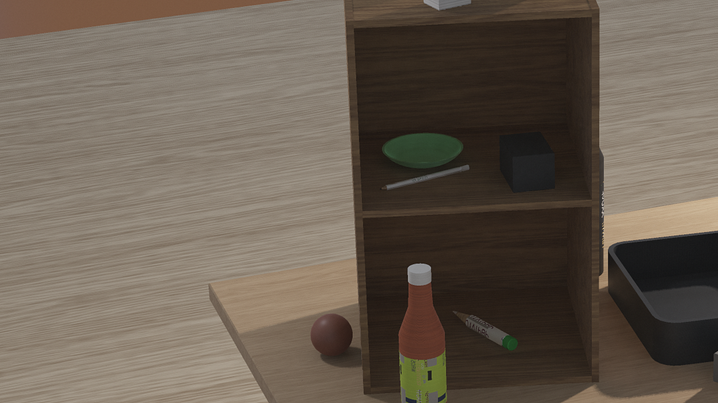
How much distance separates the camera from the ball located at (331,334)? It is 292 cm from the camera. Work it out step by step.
Distance from the camera ≈ 292.0 cm (from the question)
So the depth is 292.0 cm.
